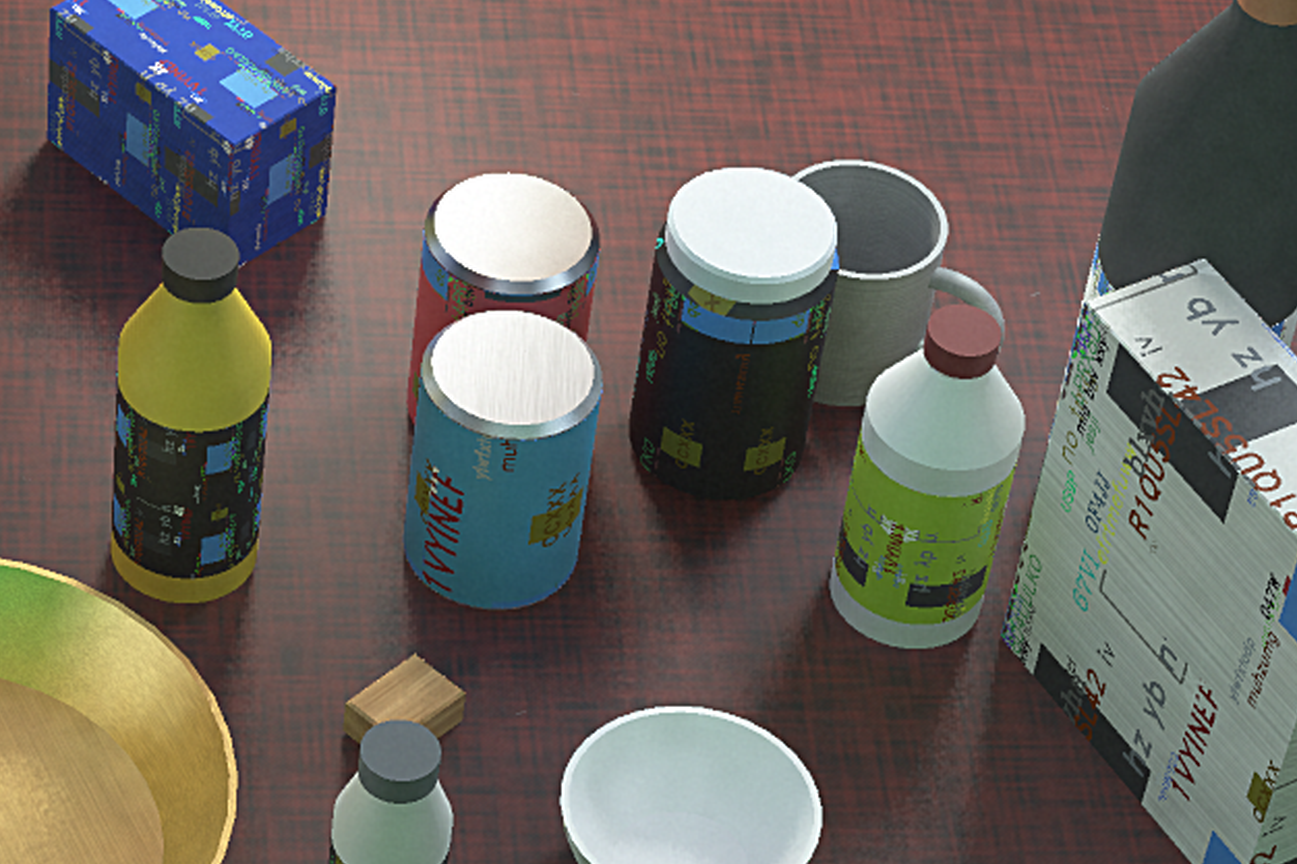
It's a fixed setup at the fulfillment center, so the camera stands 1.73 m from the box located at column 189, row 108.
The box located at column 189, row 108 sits 1.73 m from the camera.
